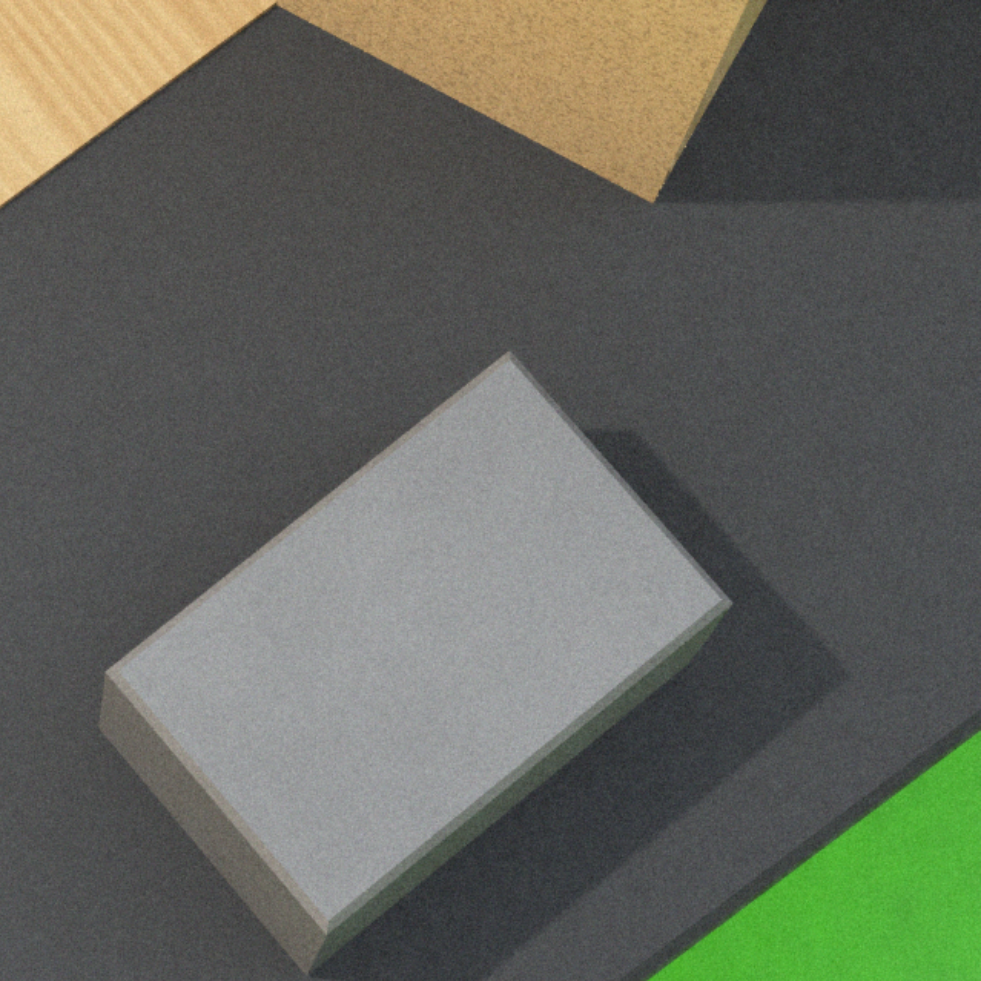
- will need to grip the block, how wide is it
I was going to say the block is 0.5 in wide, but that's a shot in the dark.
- Approx. 2.1 in
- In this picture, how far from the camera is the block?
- Approx. 22.8 in
